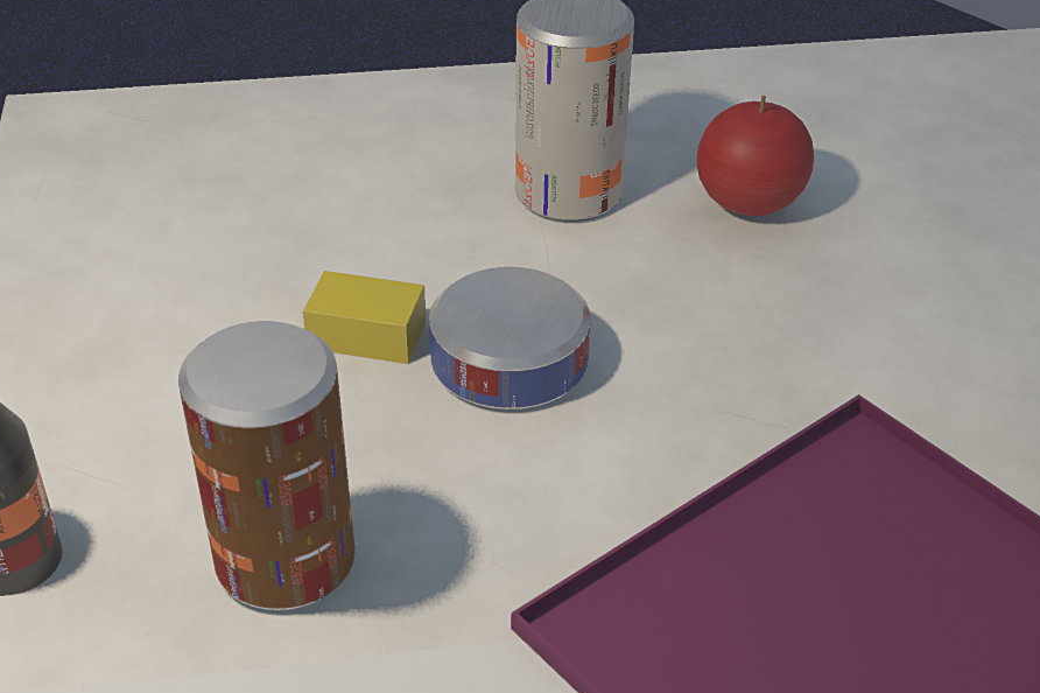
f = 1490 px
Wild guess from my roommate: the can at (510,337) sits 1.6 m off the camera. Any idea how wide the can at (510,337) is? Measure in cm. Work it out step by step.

Depth ≈ 77.1 cm
Endpoints: (430, 338), (589, 338)
Apparent size = 589 - 430 = 159 px
True size = depth × apparent size / focal length = 77.1 × 159 / 1490 = 8.2 cm
